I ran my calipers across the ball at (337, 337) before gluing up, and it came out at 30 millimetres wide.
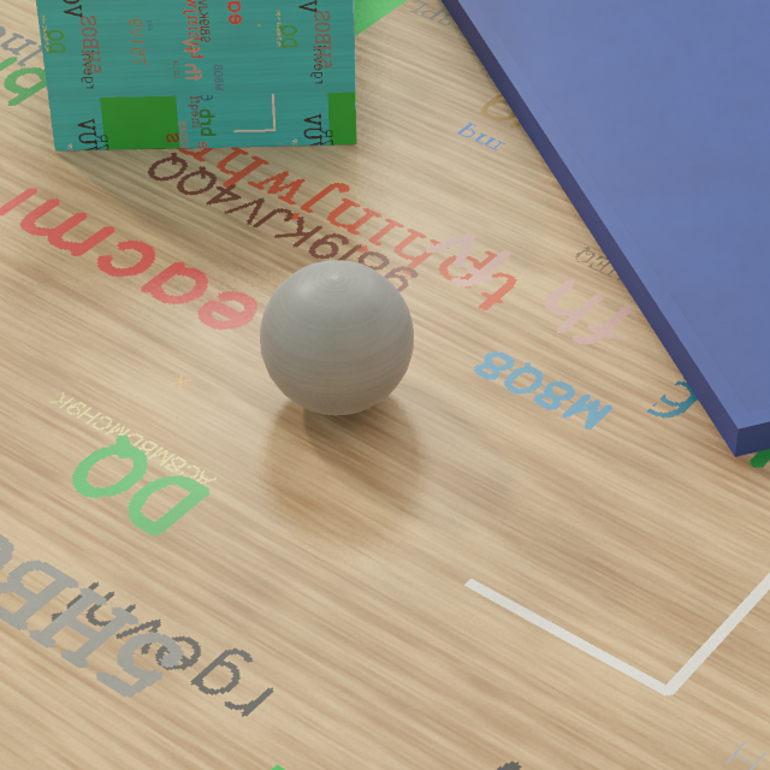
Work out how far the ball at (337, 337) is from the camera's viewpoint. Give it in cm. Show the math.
Real size ≈ 3.0 cm (given)
Endpoints: (260, 337), (413, 337)
Apparent size = 413 - 260 = 153 px
Focal length ≈ 2350 px
Distance from the camera = focal length · real size / apparent size = 2350 · 3.0 / 153 = 46.1 cm
